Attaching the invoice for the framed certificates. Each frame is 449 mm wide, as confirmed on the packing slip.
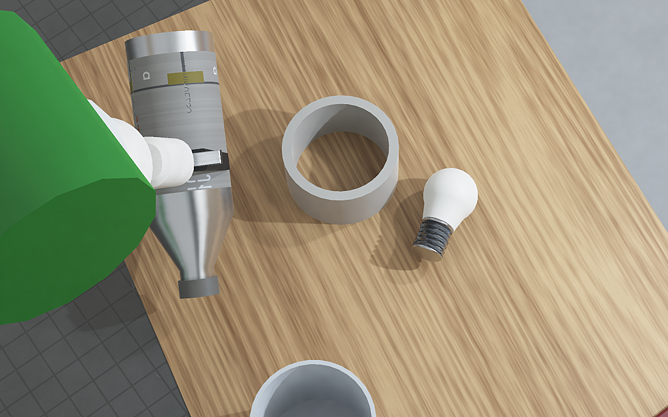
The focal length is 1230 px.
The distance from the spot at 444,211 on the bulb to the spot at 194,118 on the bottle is 204 mm.
